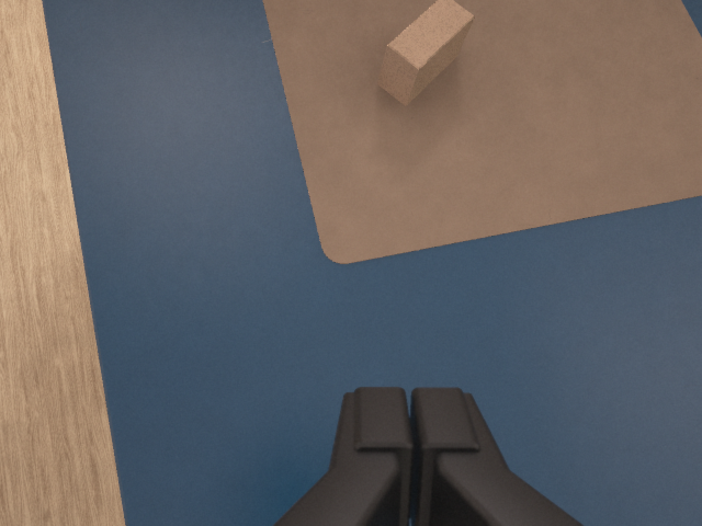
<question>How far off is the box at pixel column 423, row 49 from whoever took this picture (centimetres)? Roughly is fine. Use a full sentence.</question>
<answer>In camera coordinates, the box at pixel column 423, row 49 has a depth of 32 centimeters.</answer>
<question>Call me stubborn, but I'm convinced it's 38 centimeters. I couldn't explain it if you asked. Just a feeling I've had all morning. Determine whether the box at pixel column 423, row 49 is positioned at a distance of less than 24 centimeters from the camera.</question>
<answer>no</answer>
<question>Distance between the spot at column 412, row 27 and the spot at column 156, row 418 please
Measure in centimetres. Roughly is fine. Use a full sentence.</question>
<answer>A string stretched from the spot at column 412, row 27 to the spot at column 156, row 418 would measure 27 centimeters.</answer>
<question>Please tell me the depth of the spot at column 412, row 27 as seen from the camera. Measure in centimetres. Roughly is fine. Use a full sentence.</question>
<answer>The camera is separated from the spot at column 412, row 27 by 33 centimeters.</answer>
